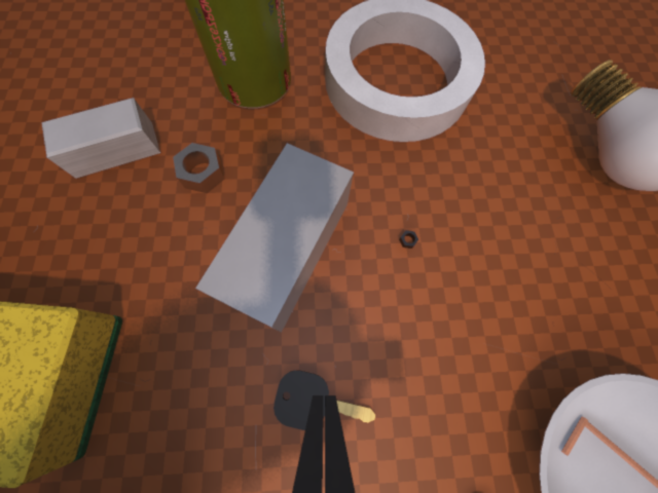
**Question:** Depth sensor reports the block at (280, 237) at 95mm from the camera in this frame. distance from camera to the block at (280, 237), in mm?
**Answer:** 95mm

